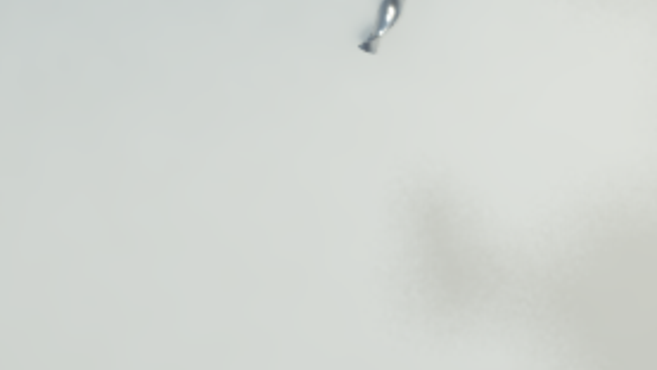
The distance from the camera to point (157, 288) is 13.9 in.
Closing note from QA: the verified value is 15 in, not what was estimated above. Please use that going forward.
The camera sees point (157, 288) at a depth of 15 in.
